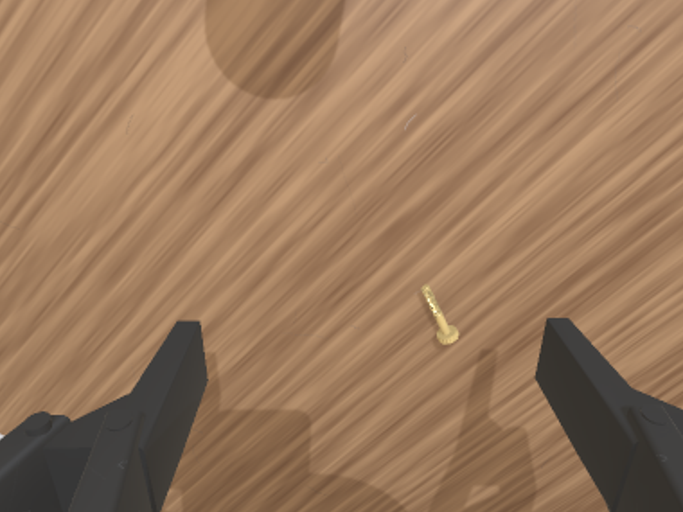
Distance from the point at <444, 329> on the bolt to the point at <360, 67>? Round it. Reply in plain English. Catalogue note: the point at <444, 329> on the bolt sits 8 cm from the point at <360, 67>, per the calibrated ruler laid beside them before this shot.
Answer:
From what you told me, 8 cm.
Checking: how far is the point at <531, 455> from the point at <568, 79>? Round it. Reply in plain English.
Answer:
I get 13 cm.
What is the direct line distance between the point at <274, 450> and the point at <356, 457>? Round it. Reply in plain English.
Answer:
3 cm
